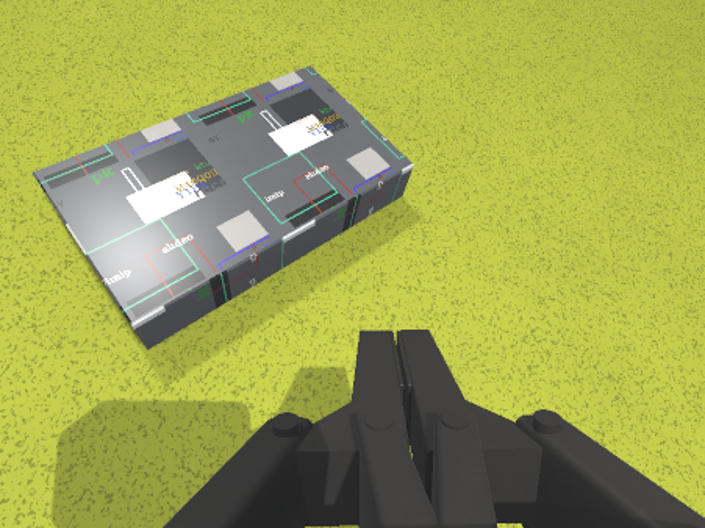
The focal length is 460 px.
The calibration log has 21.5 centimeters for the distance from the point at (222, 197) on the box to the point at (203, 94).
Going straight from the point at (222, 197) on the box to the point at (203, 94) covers 21.5 centimeters.
